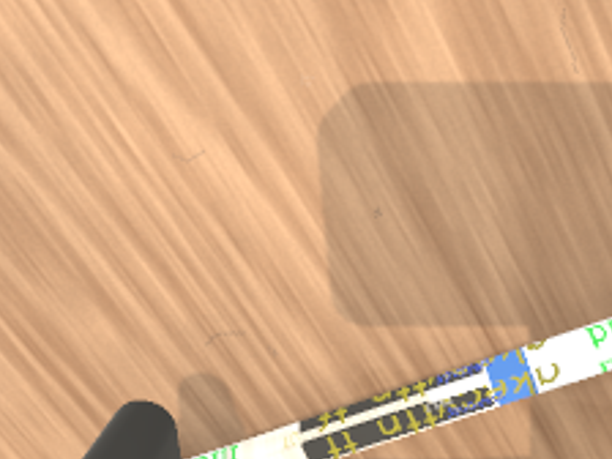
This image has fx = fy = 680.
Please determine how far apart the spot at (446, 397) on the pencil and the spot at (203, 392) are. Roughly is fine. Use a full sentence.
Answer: The straight-line distance between the spot at (446, 397) on the pencil and the spot at (203, 392) is 2 in.
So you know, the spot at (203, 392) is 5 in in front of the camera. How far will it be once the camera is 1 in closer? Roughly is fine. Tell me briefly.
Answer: That comes to 4 in.
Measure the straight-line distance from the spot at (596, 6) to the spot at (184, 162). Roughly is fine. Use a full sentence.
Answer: The segment joining the spot at (596, 6) and the spot at (184, 162) has a length of 3 in.
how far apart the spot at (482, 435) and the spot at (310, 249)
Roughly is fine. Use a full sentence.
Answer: Measured in 3D, the distance from the spot at (482, 435) to the spot at (310, 249) is 2 in.
